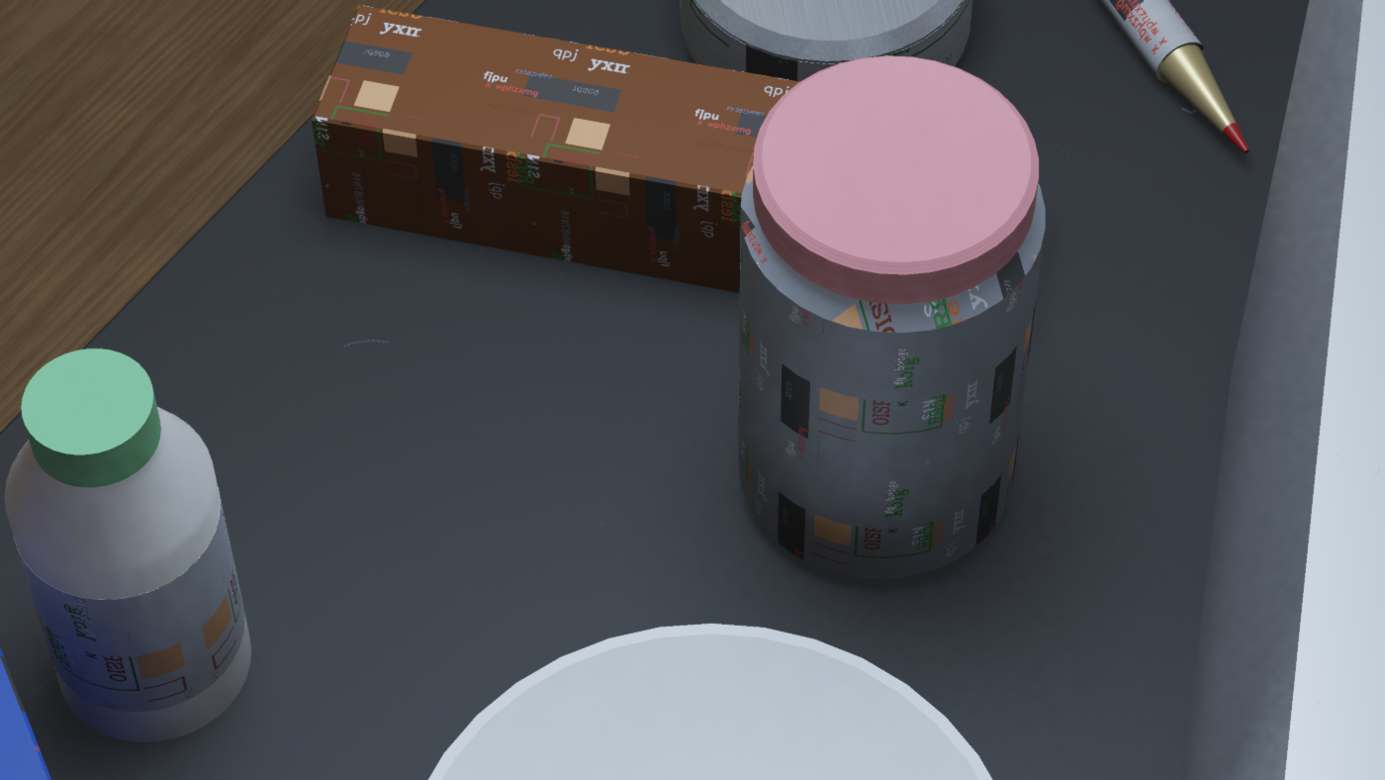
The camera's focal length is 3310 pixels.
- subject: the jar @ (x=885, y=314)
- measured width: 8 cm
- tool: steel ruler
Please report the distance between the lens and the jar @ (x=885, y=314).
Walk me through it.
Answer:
Physical size = 8.0 cm (given)
Edge pixels: (740, 316), (1033, 319)
Size in the image = √((1033 - 740)² + (319 - 316)²) = 293 px
Distance from the camera = focal length · physical size / size in the image = 3310 · 8.0 / 293 = 90.4 cm
